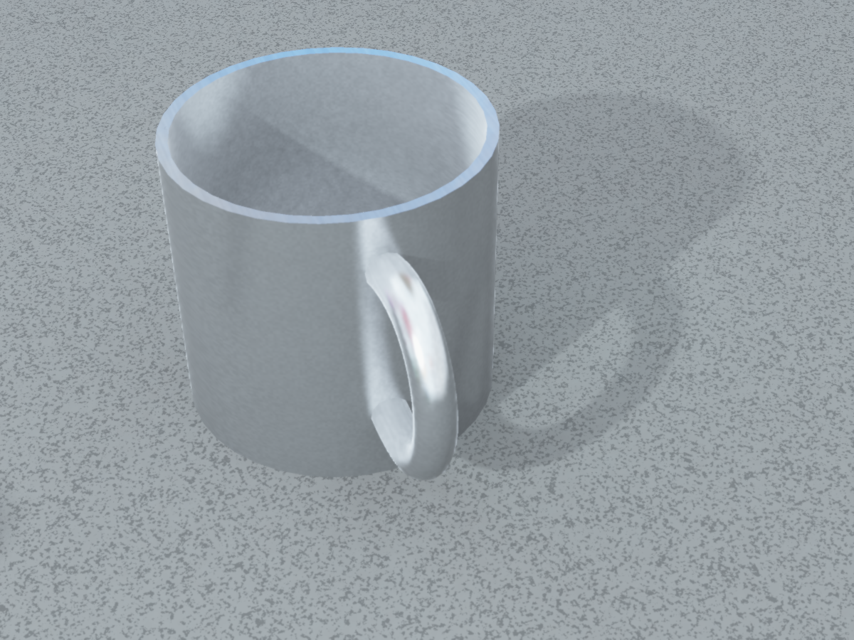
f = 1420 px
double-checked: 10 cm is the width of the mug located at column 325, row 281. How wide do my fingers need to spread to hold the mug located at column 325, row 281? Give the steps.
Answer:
Actual span = 10.0 cm, as given
There's nothing to calculate: the width is 10.0 cm.
